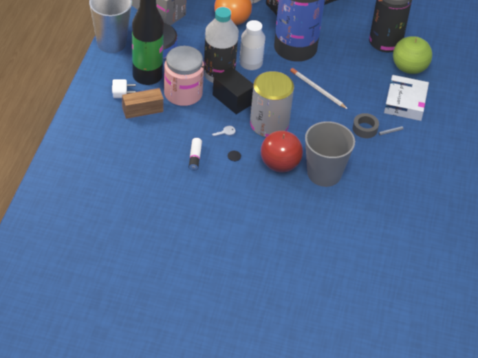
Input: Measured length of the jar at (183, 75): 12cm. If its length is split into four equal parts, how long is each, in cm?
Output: 3cm.
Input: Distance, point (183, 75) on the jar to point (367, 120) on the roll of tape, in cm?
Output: Around 38cm.
